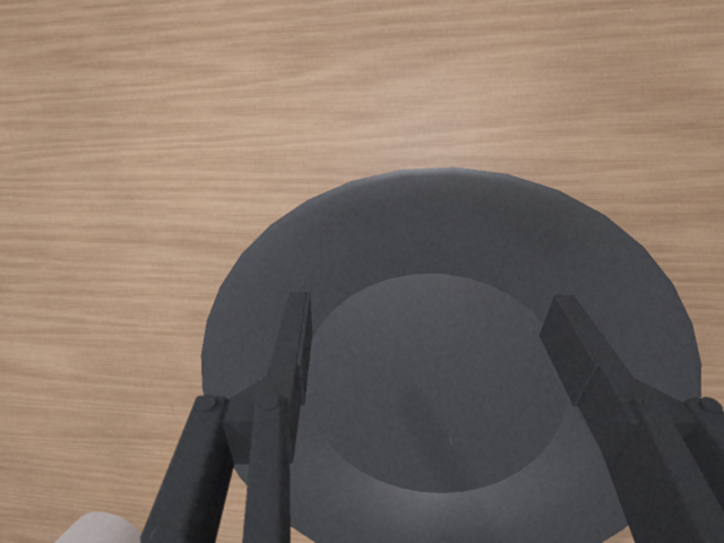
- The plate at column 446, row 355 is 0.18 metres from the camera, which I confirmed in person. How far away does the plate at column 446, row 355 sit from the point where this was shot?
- The depth is 0.18 metres.
